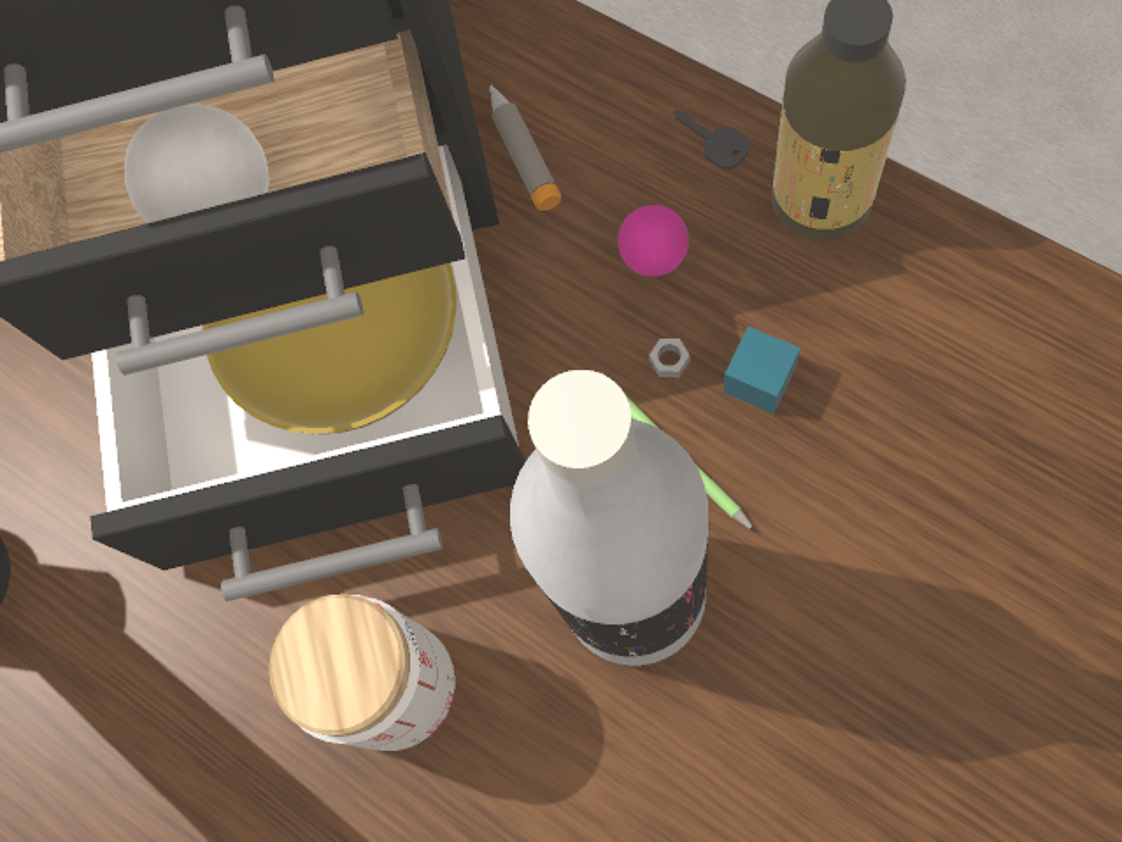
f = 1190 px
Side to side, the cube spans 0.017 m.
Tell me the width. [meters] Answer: 0.017 m.
